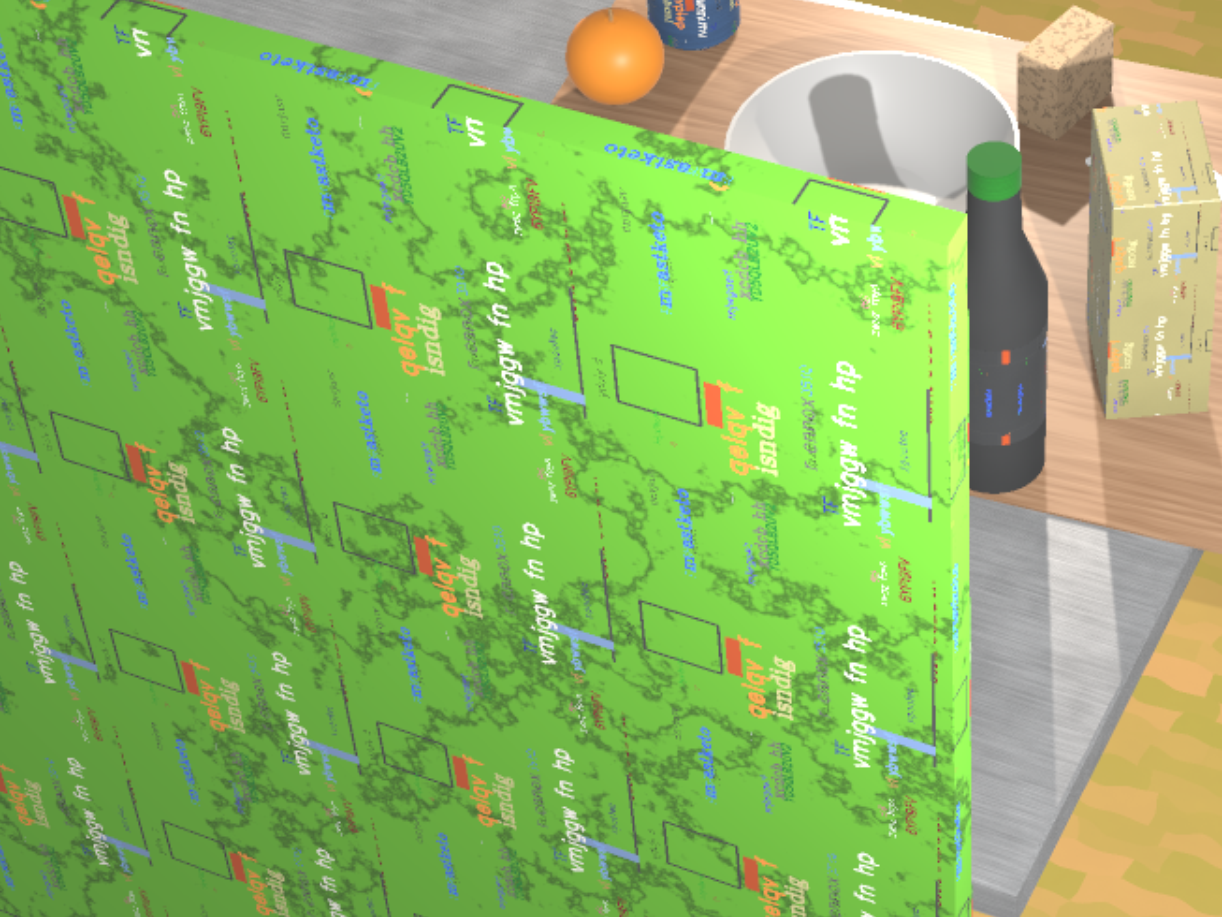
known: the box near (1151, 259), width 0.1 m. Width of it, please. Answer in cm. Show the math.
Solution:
Physical span ≈ 10.0 cm (given)
No estimate is needed, so the answer is 10.0 cm.
